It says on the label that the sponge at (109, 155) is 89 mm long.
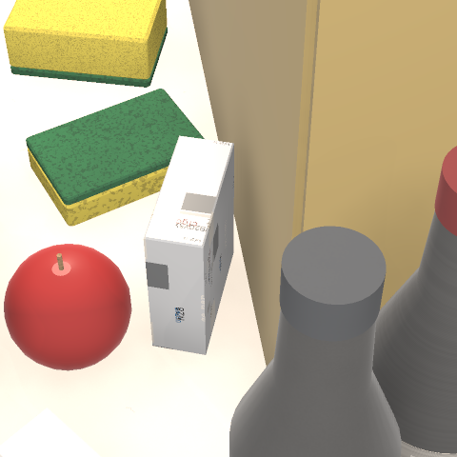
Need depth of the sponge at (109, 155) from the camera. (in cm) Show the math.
Real size ≈ 8.9 cm (from the question)
Endpoints: (42, 185), (192, 124)
Size in the image = √((192 - 42)² + (185 - 124)²) = 162 px
Focal length ≈ 1090 px
Distance from the camera = focal length · real size / size in the image = 1090 · 8.9 / 162 = 59.9 cm
